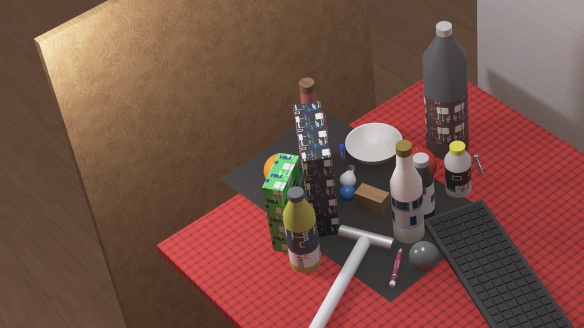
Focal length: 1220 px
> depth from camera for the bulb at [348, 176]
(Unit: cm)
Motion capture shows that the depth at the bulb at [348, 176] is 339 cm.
339 cm
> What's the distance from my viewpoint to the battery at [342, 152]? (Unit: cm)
351 cm
